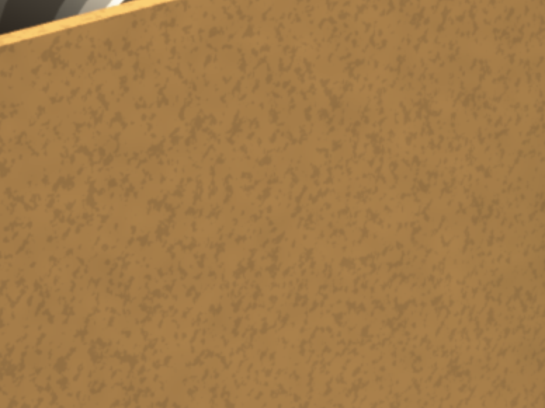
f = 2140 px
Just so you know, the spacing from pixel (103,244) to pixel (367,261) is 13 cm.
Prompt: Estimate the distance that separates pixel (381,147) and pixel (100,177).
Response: Approx. 13.1 cm

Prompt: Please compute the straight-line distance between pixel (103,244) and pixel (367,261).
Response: 13 cm

